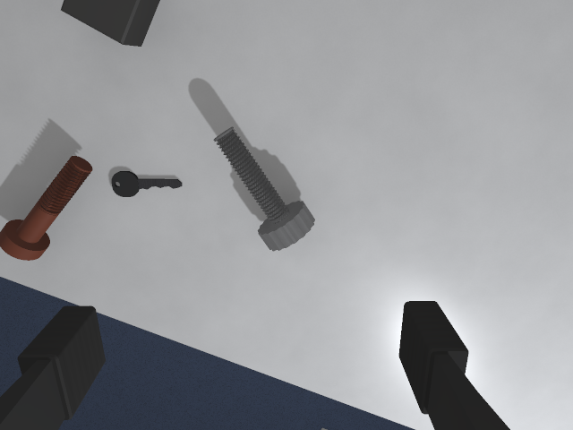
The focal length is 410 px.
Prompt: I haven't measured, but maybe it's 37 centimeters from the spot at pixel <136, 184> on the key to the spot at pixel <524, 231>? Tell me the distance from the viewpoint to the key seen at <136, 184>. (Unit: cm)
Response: 29

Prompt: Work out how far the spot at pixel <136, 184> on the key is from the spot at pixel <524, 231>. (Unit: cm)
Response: 29

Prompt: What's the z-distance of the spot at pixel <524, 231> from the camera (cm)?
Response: 31

